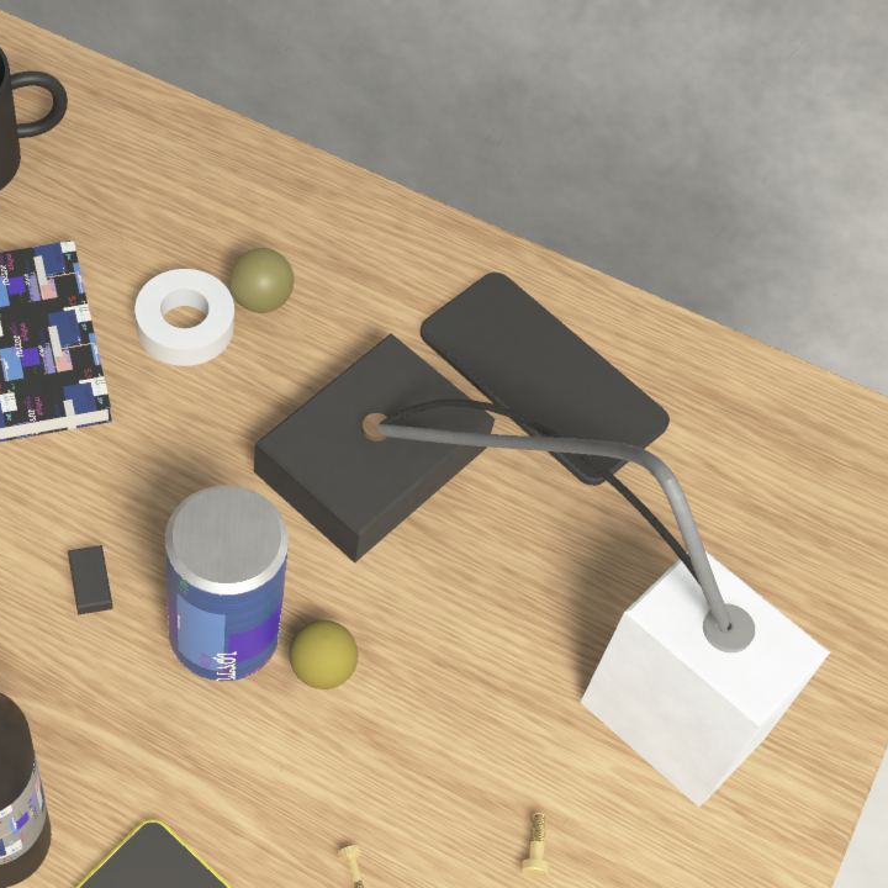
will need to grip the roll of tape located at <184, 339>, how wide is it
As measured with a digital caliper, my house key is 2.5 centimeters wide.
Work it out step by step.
Distance ≈ 110.8 cm
Opposite edges: (136, 317), (233, 317)
Apparent size = 233 − 136 = 97 px
Focal length ≈ 1710 px
True size = distance × apparent size ÷ focal length = 110.8 × 97 ÷ 1710 = 6.3 cm
